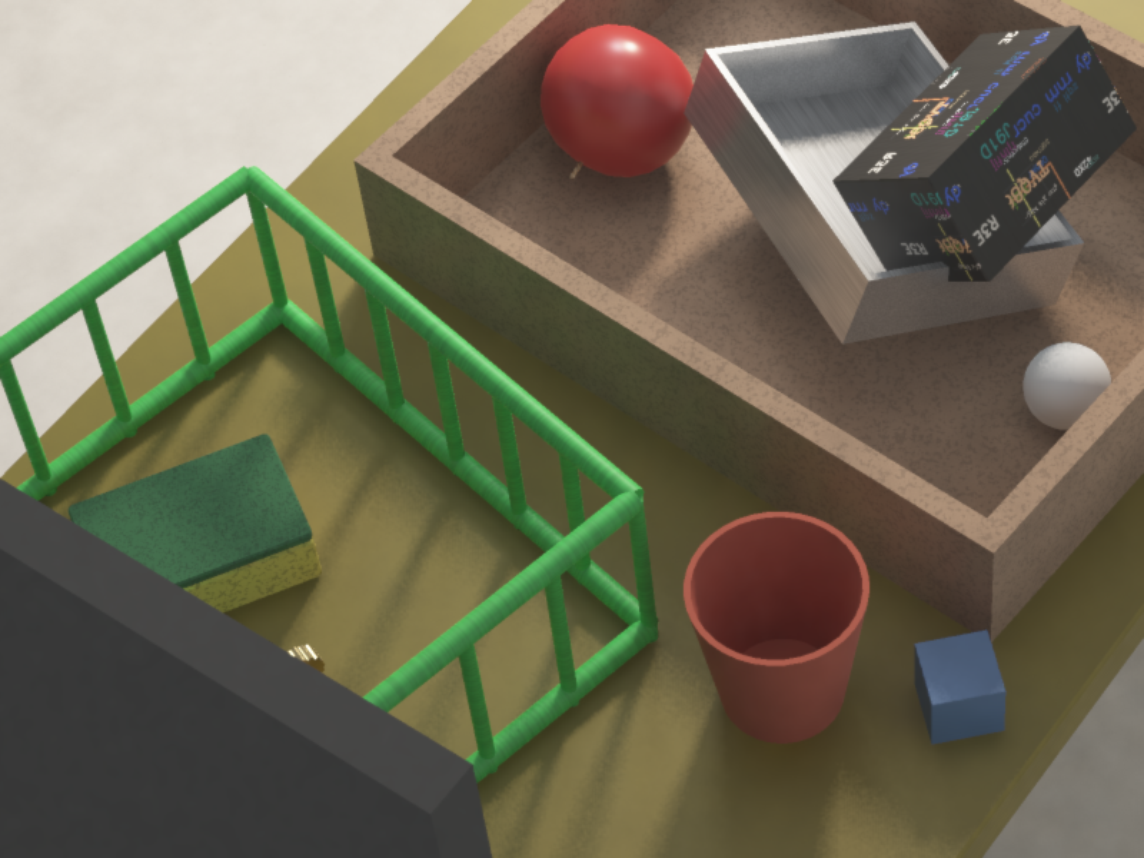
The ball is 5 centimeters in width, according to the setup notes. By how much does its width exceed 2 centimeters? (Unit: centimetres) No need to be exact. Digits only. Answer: 3
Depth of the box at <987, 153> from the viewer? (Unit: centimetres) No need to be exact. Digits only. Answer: 184
